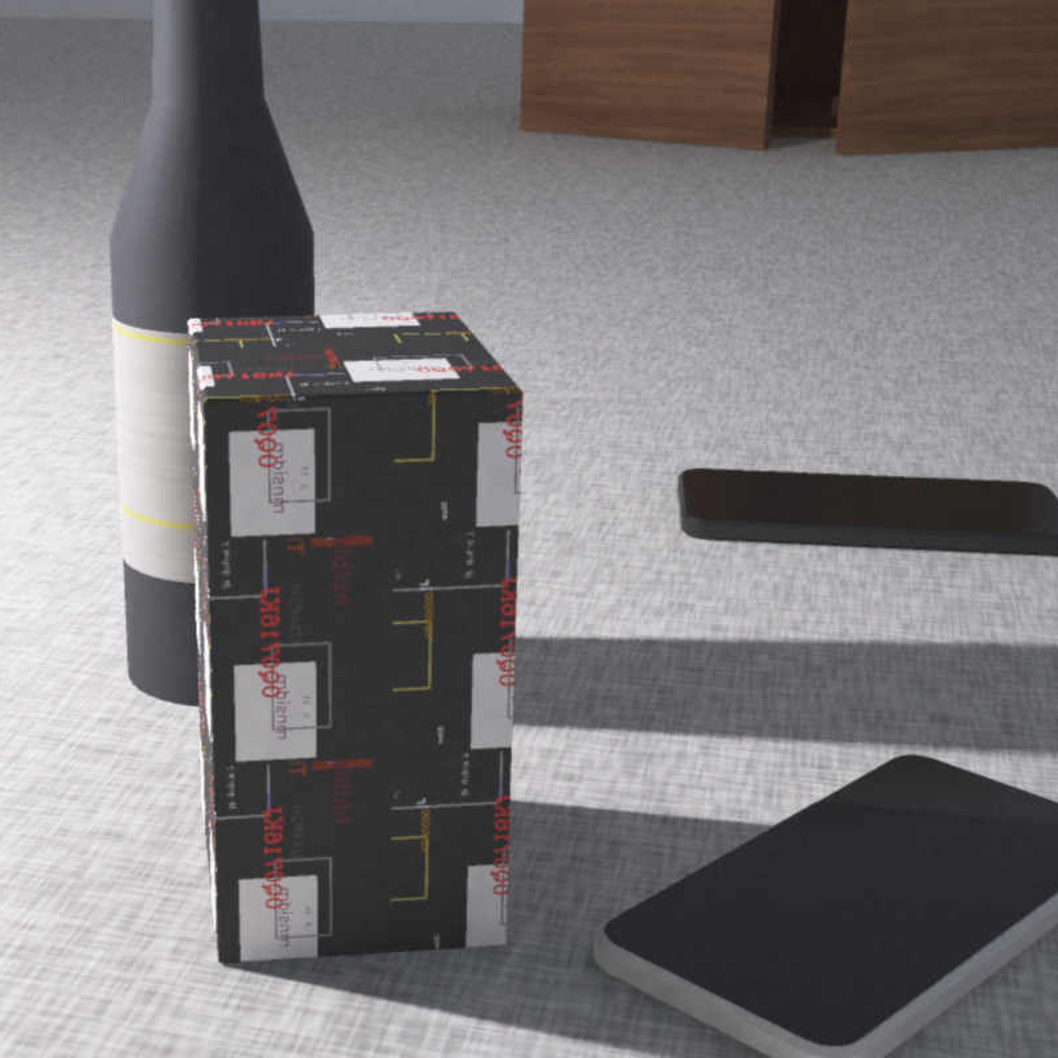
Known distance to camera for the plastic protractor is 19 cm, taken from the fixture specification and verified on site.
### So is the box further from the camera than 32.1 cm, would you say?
yes

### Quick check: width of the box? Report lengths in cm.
It's about 6.9 cm across.

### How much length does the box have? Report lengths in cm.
around 15 cm

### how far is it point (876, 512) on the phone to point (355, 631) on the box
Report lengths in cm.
That's roughly 36.7 cm.

